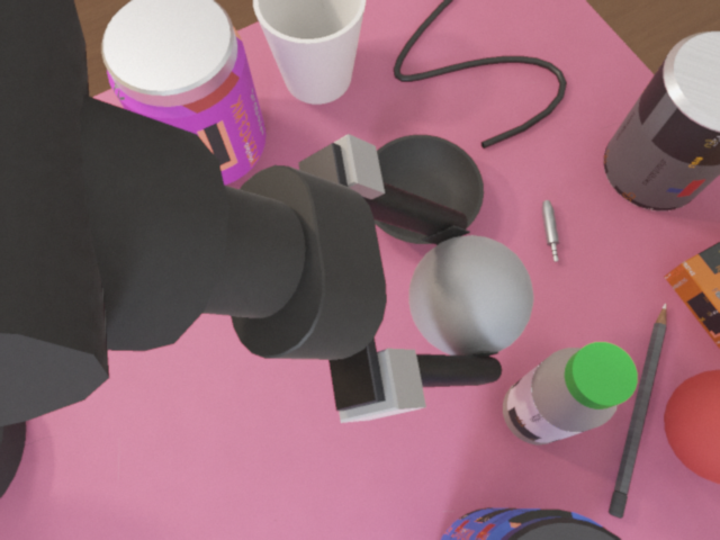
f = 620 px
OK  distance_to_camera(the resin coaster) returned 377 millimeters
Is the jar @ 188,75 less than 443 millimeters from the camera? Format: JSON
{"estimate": true}

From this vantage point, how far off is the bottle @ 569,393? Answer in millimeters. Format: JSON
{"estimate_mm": 303}

